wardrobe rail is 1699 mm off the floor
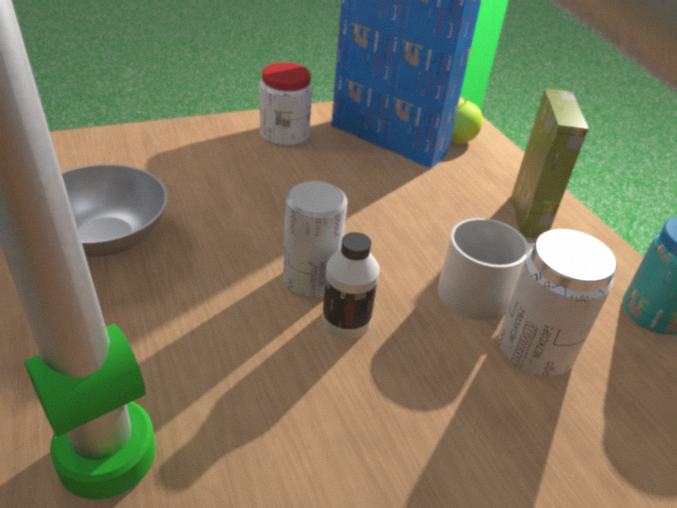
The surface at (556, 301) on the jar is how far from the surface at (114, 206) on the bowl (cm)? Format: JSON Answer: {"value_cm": 55.2}
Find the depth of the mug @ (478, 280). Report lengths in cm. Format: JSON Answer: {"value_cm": 68.1}
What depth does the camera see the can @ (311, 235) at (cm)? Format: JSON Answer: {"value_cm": 66}
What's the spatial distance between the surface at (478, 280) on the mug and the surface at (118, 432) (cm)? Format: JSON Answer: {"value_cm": 39.3}
